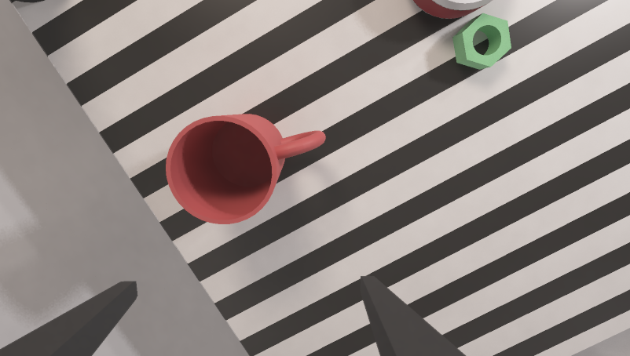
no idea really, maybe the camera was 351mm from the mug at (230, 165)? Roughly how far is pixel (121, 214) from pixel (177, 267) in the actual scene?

145mm

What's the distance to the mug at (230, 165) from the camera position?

327mm

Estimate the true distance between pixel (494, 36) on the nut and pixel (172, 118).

295mm

